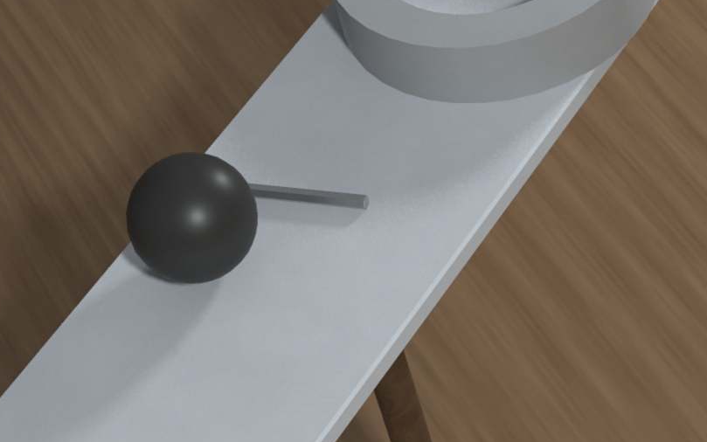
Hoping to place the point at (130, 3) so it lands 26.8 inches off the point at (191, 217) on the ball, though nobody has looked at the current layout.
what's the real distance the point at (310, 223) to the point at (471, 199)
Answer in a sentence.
The direct distance between the point at (310, 223) and the point at (471, 199) works out to 2 inches.
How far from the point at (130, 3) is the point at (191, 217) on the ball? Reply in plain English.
Straight-line distance, the point at (191, 217) on the ball to the point at (130, 3): 19.6 inches.
